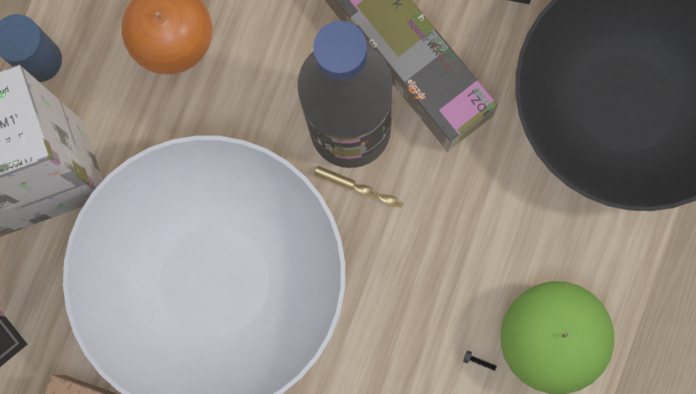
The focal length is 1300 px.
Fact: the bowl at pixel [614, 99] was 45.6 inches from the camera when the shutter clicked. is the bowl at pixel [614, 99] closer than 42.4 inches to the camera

No

